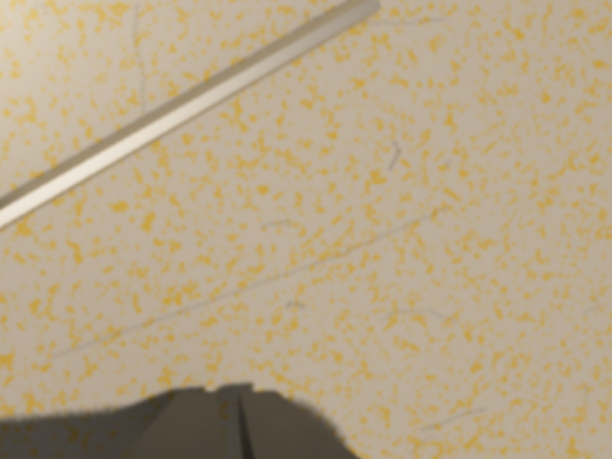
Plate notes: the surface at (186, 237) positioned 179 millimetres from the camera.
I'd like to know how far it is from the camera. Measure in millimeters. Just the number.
179
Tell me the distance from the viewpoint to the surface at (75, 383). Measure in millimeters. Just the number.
173
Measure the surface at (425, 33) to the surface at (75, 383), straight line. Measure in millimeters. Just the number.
100
